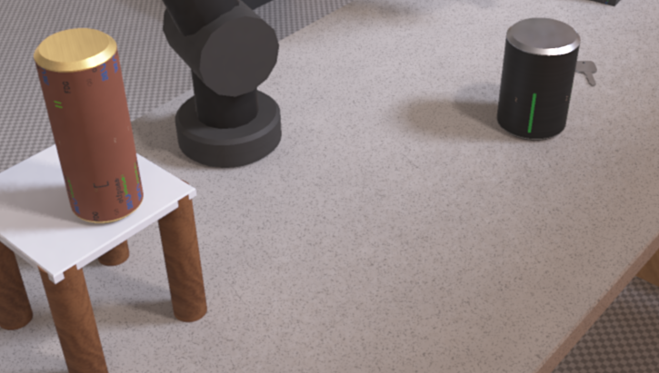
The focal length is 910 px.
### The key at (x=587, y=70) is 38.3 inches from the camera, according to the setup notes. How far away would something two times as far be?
76.6 inches.

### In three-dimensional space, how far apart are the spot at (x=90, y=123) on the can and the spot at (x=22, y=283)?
~7.4 inches.

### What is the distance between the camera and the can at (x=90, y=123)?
~21.7 inches.

